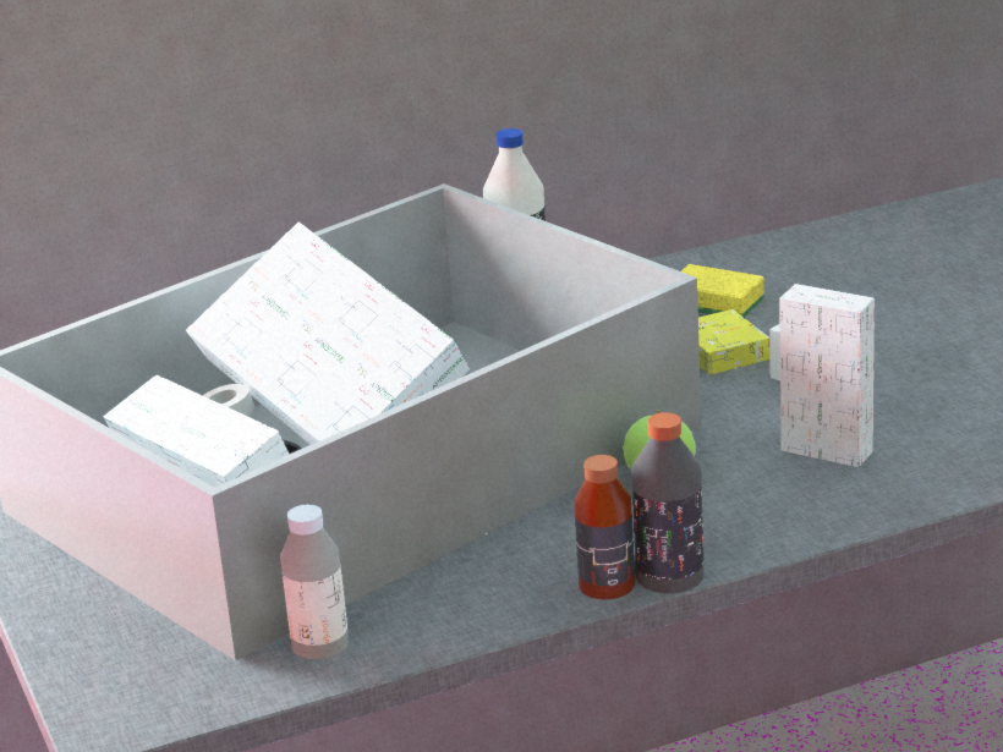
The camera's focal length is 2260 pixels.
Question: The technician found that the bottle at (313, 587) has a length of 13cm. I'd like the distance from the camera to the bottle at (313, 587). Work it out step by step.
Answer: True size ~ 13.0 cm, as given
Edge pixels: (303, 505), (322, 658)
Size in the image = sqrt((322 - 303)**2 + (658 - 505)**2) = 154 px
Distance = focal length * true size / size in the image = 2260 * 13.0 / 154 = 190.8 cm
